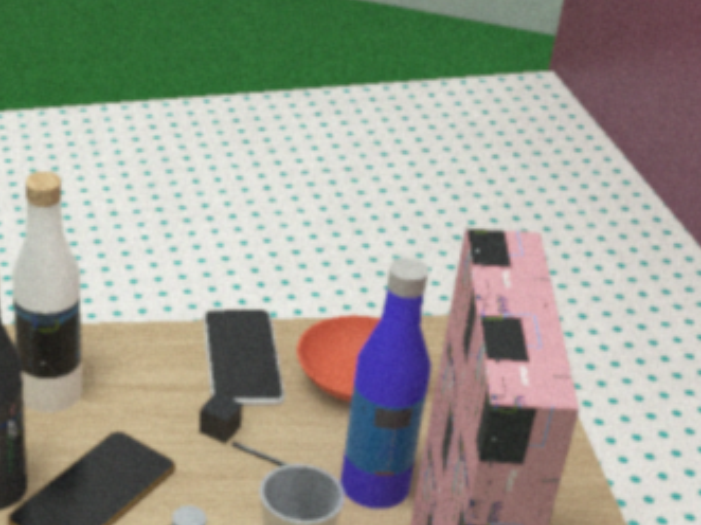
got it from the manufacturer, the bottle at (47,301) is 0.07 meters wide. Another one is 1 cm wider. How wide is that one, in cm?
8 cm
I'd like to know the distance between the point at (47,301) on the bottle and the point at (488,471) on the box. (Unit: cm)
57.2 cm
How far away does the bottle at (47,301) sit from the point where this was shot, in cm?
154.5 cm
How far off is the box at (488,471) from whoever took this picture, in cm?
113.2 cm
